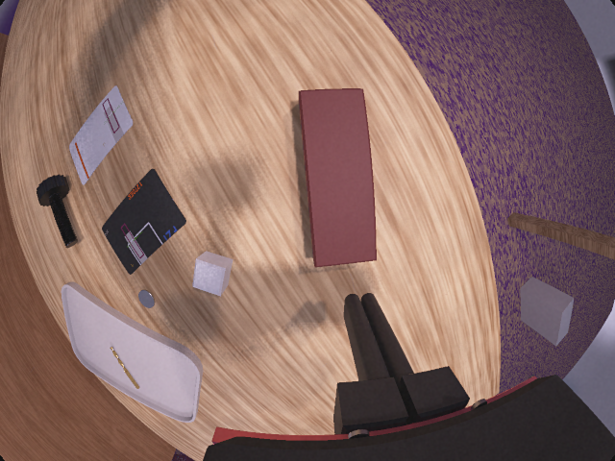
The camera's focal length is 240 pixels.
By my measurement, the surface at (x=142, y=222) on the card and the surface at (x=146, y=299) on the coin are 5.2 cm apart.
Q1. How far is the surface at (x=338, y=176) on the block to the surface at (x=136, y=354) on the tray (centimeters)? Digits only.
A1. 19.8

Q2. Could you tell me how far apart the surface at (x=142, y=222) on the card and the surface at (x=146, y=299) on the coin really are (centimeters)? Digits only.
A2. 5.2

